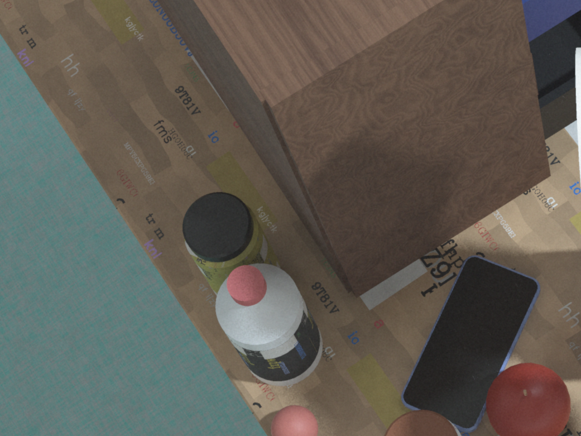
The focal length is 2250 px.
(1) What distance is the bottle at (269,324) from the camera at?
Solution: The camera sees the bottle at (269,324) at a depth of 1.8 meters.
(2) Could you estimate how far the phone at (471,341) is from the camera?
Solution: The distance from the camera to the phone at (471,341) is 1.9 meters.
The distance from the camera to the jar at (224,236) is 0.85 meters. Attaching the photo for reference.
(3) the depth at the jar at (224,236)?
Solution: Measured from the camera, the jar at (224,236) is 0.85 meters away.
